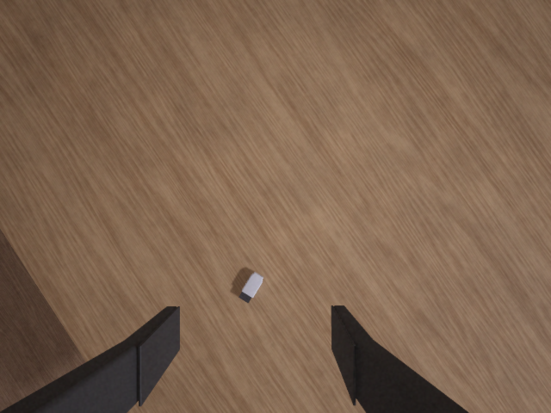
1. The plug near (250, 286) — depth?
30.3cm
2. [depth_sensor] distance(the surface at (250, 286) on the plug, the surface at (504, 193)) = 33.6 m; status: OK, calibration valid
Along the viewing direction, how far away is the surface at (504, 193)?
31.2cm
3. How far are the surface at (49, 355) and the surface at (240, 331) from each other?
128.4cm
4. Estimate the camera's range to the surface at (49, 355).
106.4cm
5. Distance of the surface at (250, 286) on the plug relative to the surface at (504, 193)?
It looks closer to 33.6cm, so I'd double-check that 33.6 m.
